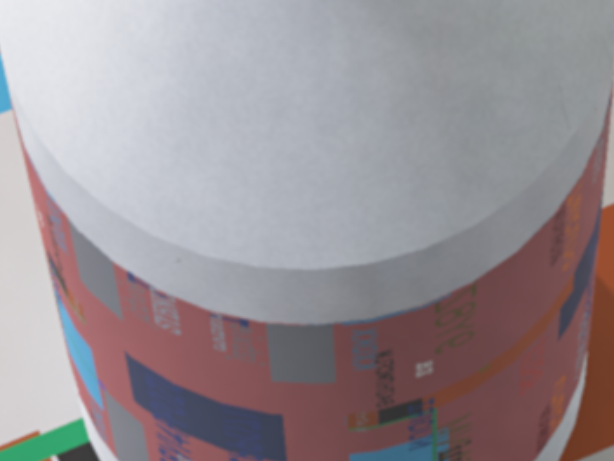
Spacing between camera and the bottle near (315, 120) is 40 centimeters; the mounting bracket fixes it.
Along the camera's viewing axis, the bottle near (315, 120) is 40 centimeters out.
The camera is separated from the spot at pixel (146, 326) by 43.8 centimeters.
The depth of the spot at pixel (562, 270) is 44.8 centimeters.
